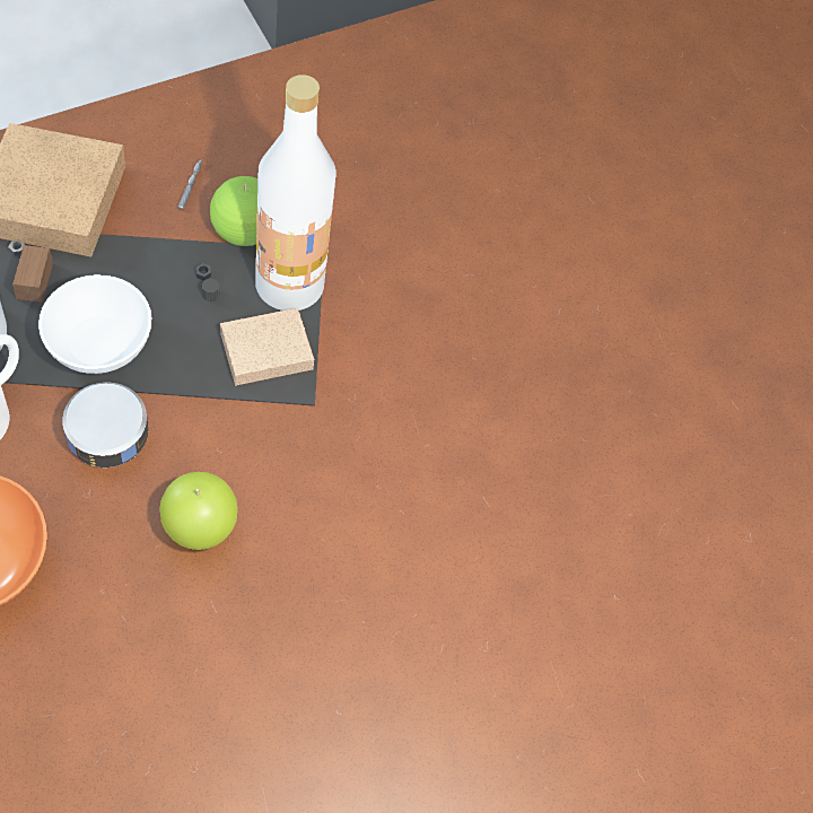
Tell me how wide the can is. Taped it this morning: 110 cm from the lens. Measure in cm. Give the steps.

Distance ~ 110.0 cm (given)
Opposite edges: (63, 425), (147, 425)
Apparent span = 147 - 63 = 84 px
Focal length ~ 1270 px
Actual span = distance * apparent span / focal length = 110.0 * 84 / 1270 = 7.3 cm
